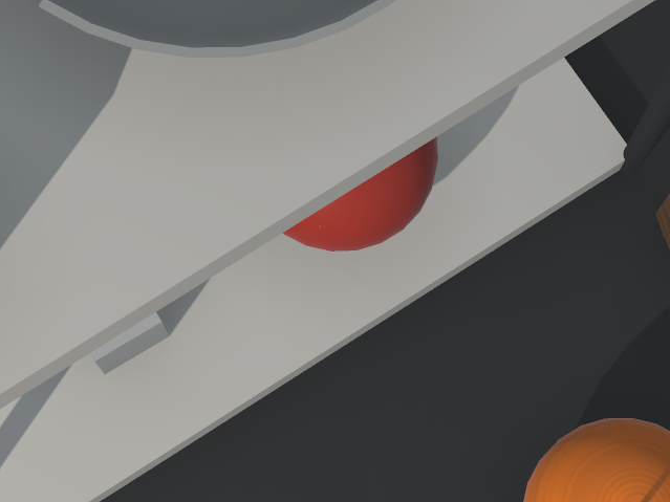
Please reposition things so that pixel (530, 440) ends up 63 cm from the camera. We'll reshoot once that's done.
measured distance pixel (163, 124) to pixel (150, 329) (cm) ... 22.3
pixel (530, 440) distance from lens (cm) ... 75
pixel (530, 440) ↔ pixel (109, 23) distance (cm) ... 34.2
